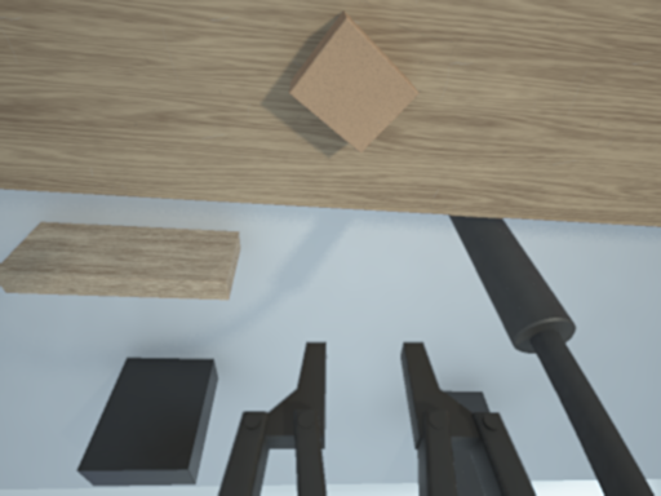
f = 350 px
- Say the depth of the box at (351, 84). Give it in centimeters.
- about 26.3 cm
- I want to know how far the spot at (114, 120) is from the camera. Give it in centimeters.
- about 30.6 cm
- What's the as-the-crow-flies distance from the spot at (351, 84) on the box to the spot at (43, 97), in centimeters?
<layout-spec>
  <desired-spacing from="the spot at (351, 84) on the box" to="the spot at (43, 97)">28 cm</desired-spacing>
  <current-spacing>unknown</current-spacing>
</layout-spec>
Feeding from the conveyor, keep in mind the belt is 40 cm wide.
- about 25.6 cm
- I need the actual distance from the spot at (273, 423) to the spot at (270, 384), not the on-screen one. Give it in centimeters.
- about 242 cm
